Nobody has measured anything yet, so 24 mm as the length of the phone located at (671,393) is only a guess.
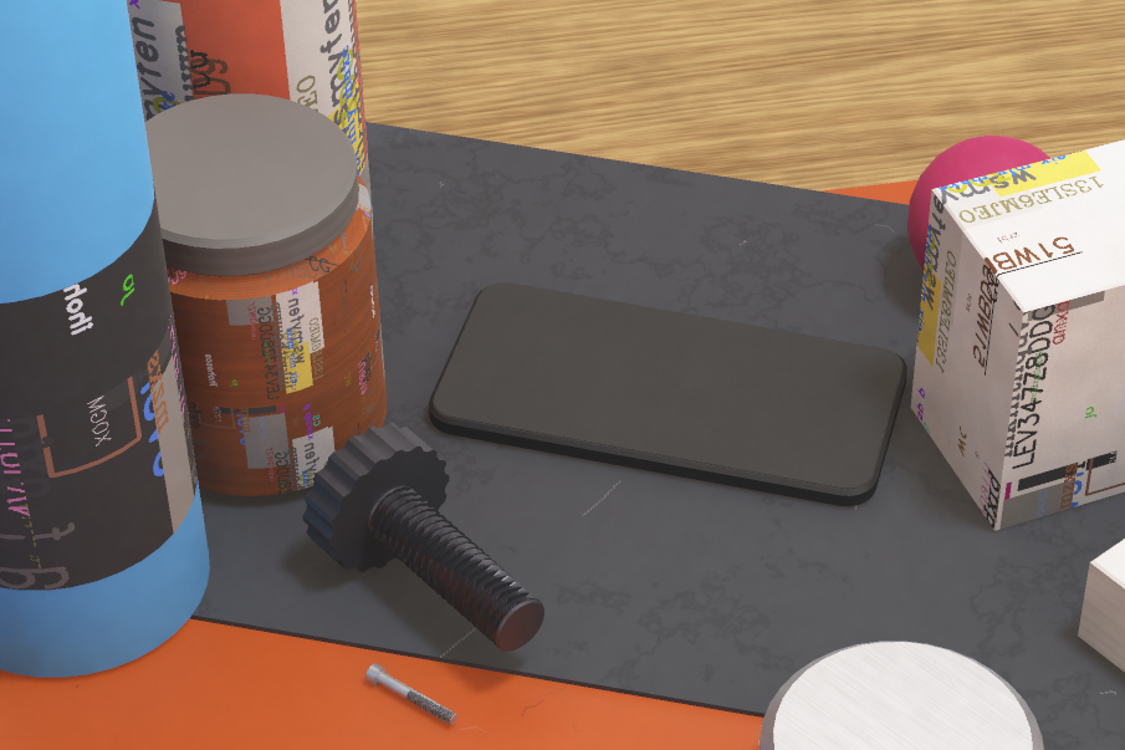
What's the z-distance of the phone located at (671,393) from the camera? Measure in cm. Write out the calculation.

Real span ≈ 15.7 cm
Edge pixels: (452, 352), (892, 432)
Span in the image = √((892 − 452)² + (432 − 352)²) = 447 px
Focal length ≈ 2870 px
Distance from the camera = focal length × real span / span in the image = 2870 × 15.7 / 447 = 100.8 cm
